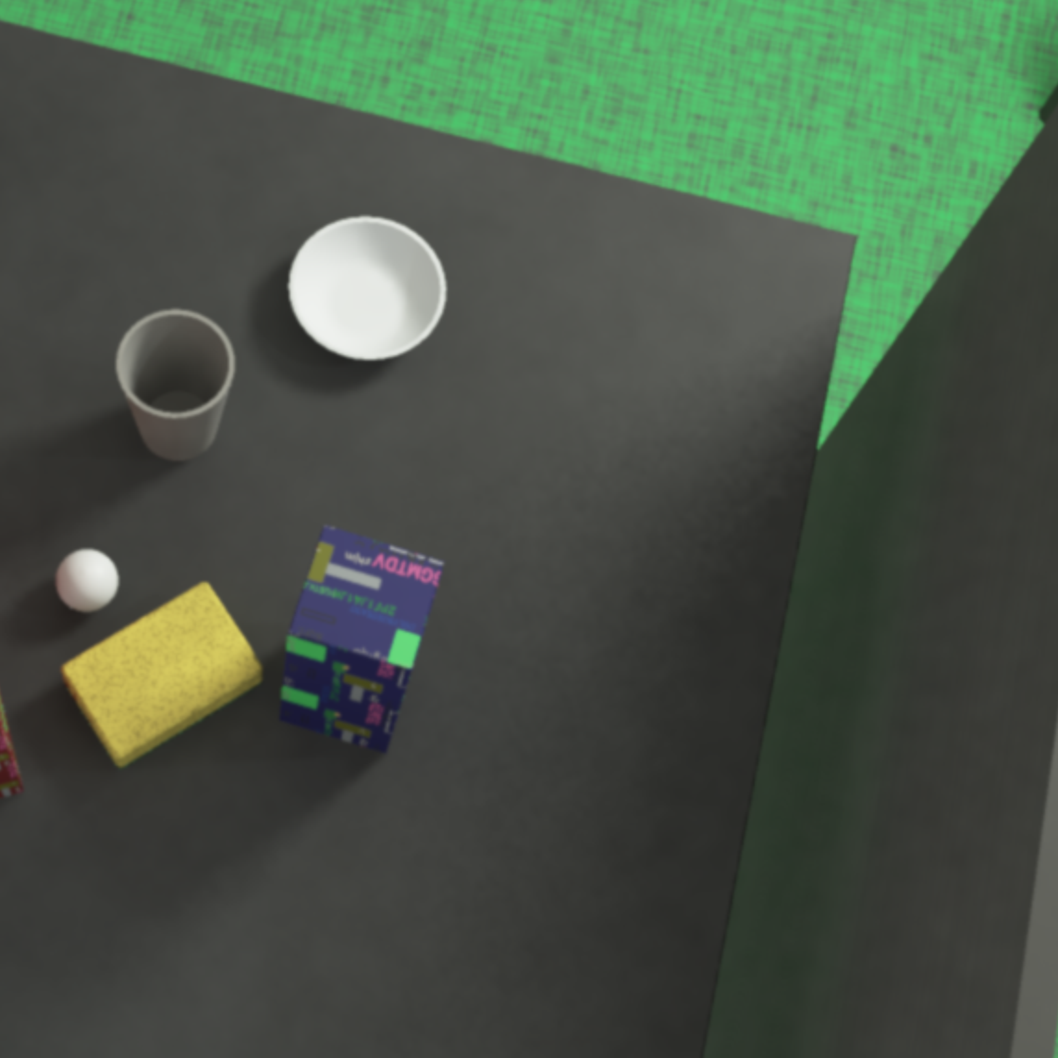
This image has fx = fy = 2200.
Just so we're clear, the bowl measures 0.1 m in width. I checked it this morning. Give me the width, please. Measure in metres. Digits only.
0.1
